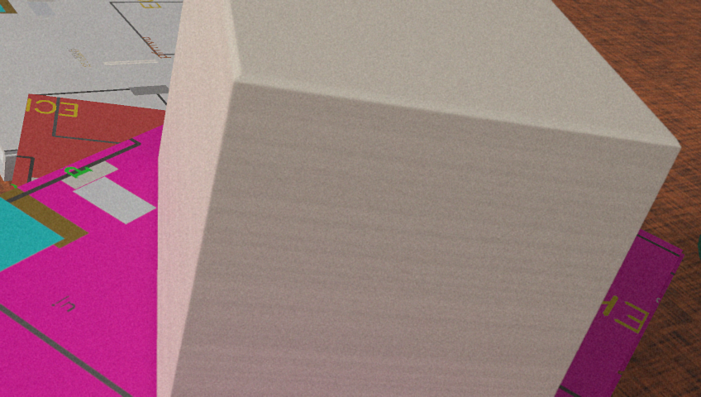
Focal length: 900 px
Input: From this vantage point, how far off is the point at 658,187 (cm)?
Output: 12.3
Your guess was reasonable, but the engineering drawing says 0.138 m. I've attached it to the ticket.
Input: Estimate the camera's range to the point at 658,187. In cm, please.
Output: 13.8
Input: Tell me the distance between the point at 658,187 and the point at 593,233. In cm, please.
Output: 1.2
